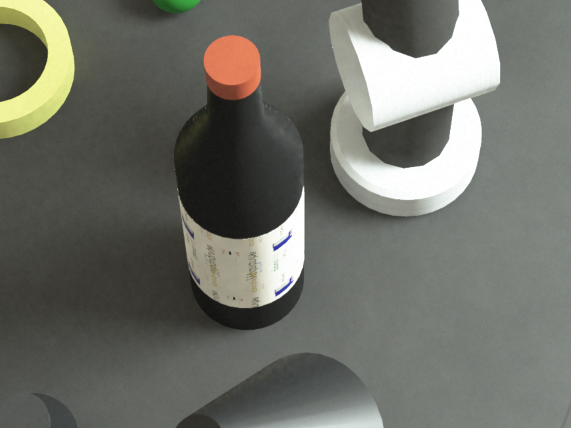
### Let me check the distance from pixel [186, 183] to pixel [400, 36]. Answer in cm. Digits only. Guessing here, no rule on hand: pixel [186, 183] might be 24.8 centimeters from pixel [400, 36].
15.9

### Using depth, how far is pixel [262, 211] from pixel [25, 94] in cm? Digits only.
28.1

